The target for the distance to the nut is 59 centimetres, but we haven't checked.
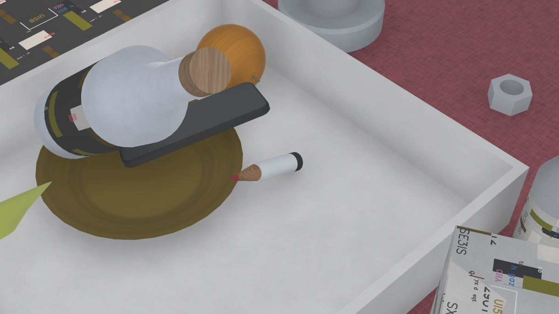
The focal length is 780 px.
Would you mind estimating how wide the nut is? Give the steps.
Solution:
Distance from the camera ≈ 80.1 cm
Opposite edges: (489, 87), (530, 102)
Span in the image = √((530 − 489)² + (102 − 87)²) = 44 px
Real span = distance from the camera × span in the image ÷ focal length = 80.1 × 44 ÷ 780 = 4.5 cm
